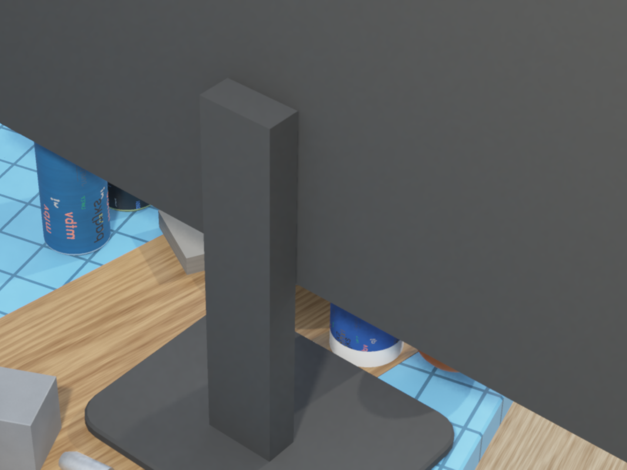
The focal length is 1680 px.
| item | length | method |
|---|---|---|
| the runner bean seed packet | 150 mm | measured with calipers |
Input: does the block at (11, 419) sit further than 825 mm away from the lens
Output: yes
